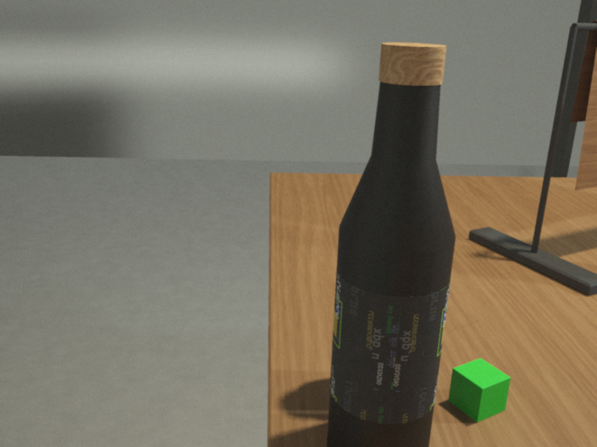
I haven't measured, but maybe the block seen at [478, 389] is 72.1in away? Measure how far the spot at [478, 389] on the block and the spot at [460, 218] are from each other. 16.1in
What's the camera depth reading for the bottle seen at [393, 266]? 11.2in
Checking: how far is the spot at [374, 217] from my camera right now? 11.3in
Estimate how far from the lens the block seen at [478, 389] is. 14.7in
